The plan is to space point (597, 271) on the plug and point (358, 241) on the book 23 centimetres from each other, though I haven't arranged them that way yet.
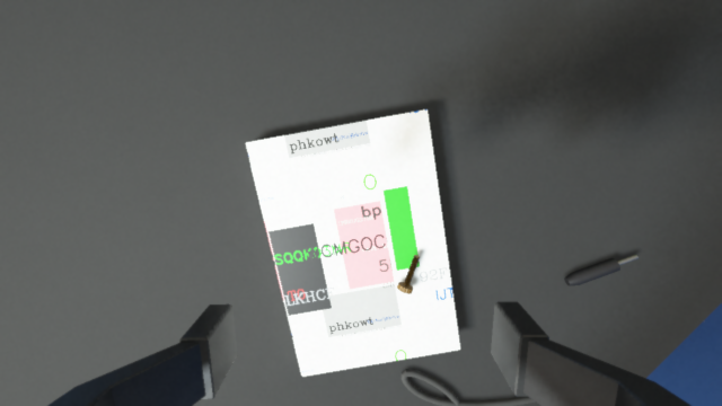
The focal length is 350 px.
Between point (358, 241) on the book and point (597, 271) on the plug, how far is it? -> 19 centimetres.
